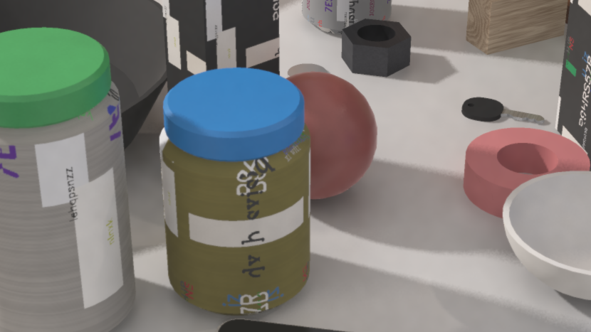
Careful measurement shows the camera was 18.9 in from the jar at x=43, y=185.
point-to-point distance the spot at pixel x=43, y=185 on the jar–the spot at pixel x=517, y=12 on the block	14.9 in
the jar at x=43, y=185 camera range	18.9 in
